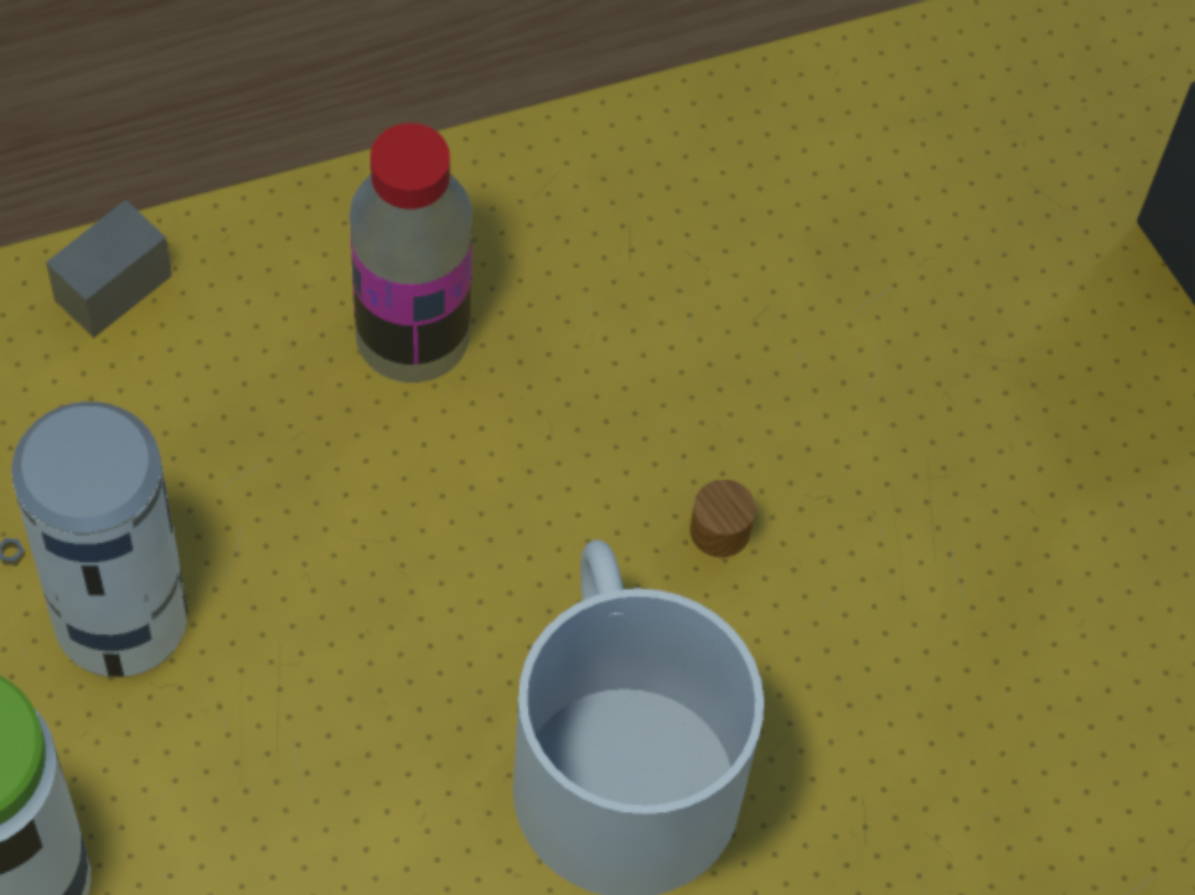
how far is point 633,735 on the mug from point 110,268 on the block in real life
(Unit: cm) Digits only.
28.7
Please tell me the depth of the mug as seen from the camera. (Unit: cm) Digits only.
115.2
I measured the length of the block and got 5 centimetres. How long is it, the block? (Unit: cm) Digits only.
5
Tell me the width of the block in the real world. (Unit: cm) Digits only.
3.6
